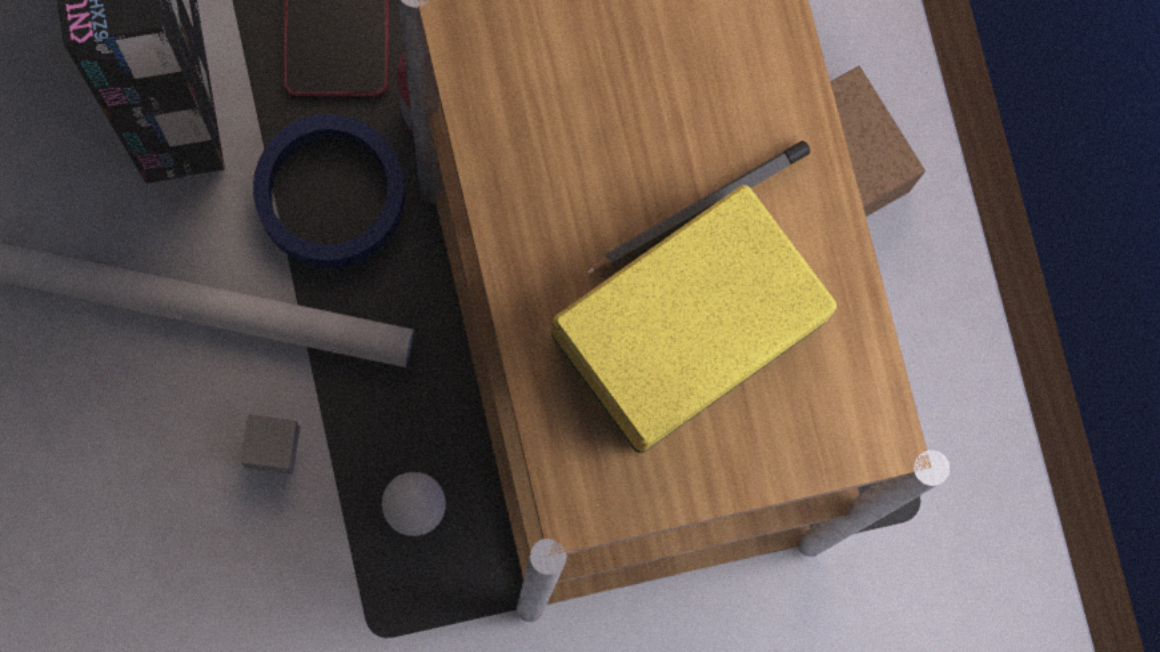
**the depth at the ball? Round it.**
Close to 135 centimetres.

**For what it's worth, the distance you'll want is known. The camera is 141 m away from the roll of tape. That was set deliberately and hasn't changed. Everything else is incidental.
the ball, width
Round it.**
About 4 centimetres across.

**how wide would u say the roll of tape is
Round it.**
Roughly 10 centimetres.

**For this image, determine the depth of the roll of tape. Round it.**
That 141 m doesn't fit this picture. I'd estimate 141 centimetres.

